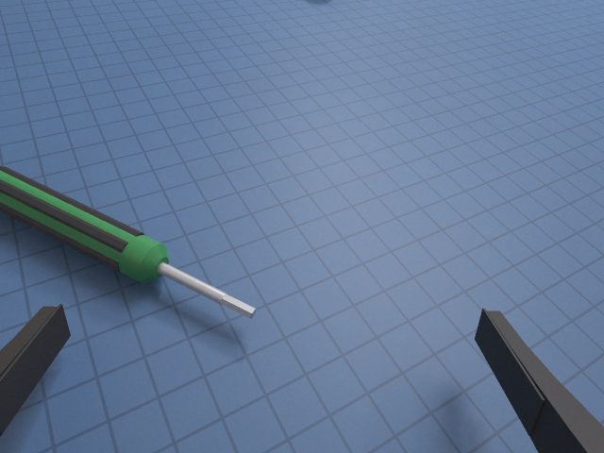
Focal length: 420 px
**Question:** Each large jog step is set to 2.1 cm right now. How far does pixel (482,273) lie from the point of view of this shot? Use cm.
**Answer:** approx. 15 cm

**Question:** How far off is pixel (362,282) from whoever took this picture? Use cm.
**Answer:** approx. 14.2 cm

